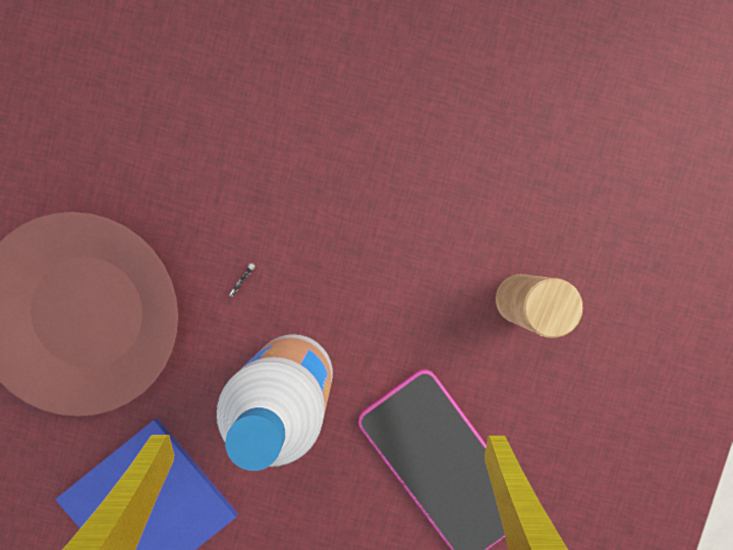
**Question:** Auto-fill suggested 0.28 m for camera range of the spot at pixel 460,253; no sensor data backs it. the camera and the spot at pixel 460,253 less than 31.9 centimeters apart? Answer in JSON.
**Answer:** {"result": false}

